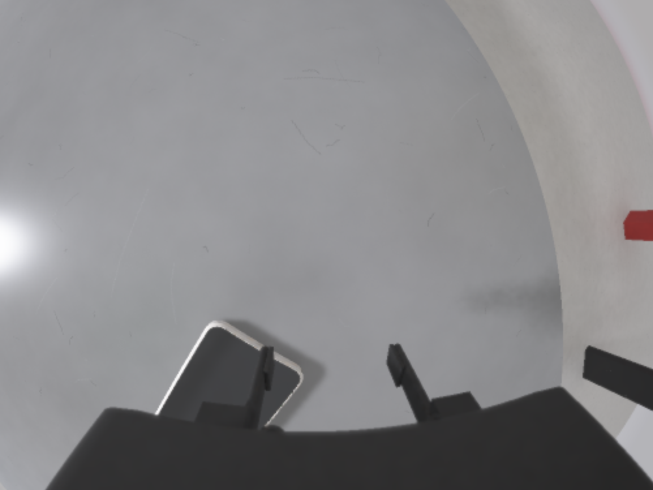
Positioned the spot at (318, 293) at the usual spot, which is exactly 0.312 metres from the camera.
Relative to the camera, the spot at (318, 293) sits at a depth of 0.312 metres.
